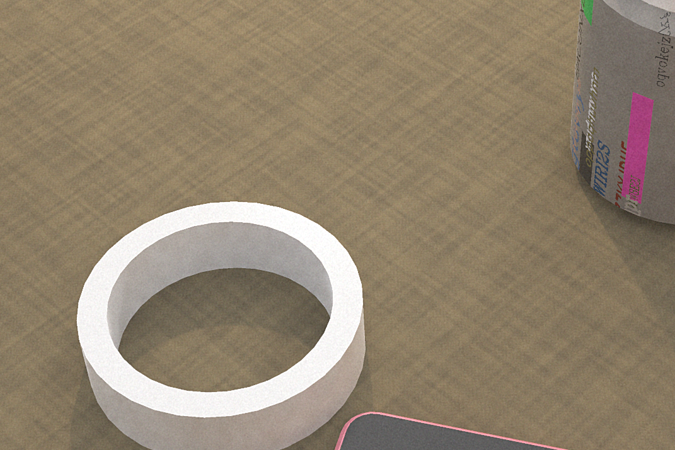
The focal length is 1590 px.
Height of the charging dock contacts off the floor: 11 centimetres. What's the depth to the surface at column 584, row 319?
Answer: About 55 centimetres.
